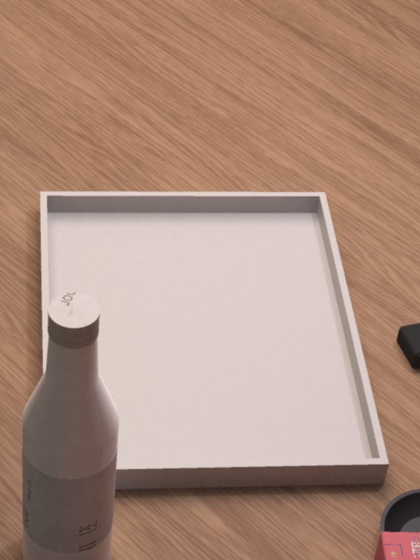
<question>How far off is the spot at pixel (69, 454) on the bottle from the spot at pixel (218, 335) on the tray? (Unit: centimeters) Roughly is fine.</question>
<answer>Taking depth into account, the spot at pixel (218, 335) on the tray and the spot at pixel (69, 454) on the bottle are 30cm apart.</answer>
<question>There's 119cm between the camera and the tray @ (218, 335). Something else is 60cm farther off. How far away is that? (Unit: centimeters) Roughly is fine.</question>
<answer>That would be 179cm.</answer>
